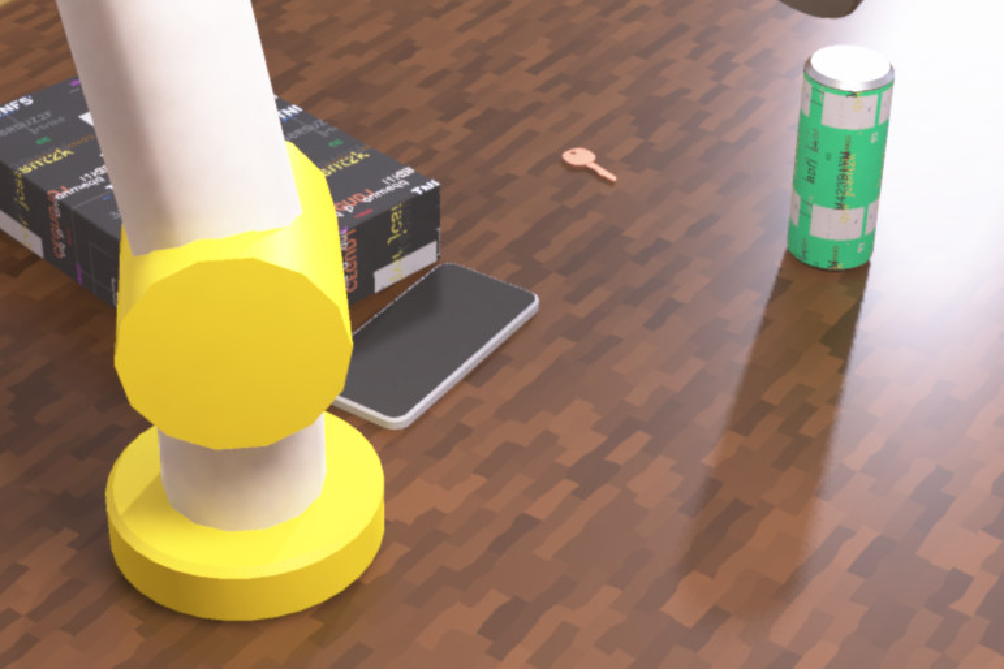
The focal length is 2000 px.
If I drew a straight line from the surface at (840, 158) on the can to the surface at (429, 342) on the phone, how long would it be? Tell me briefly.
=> Just about 270 millimeters.
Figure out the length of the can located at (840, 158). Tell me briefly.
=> Roughly 139 millimeters at its longest.
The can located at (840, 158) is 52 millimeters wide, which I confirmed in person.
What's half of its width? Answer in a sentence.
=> That comes to 26 millimeters.
